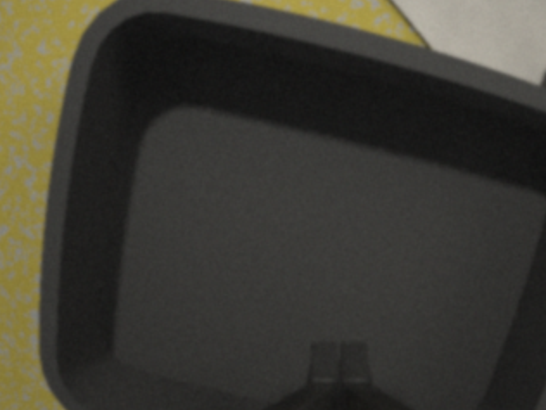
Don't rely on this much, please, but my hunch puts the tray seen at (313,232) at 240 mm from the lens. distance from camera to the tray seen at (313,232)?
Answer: 171 mm.
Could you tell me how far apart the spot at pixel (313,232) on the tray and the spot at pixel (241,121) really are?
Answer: 48 mm.
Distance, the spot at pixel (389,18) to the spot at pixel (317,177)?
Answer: 67 mm.
